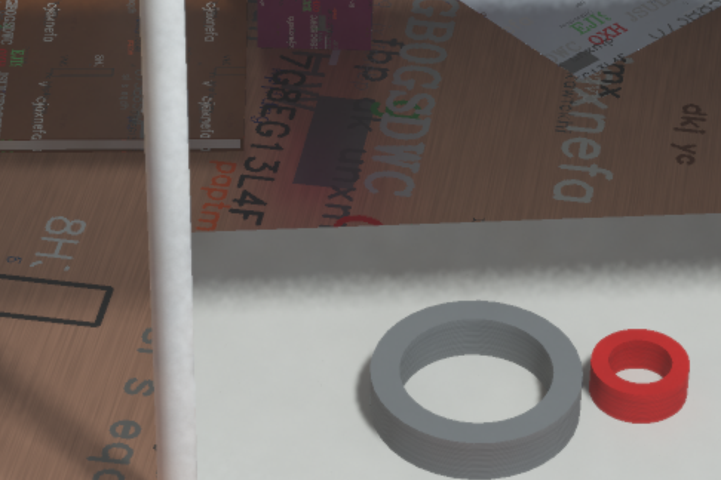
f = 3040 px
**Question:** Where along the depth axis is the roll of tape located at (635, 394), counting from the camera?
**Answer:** about 1.49m

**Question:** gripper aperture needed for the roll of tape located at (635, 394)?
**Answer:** about 0.05m

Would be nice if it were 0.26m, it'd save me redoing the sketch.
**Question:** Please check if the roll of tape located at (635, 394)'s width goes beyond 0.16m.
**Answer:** no

